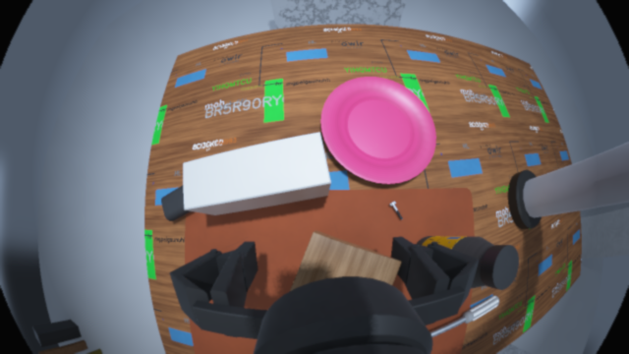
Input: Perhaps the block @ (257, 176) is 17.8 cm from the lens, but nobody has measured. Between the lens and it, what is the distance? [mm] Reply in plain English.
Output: 158 millimetres from the camera.
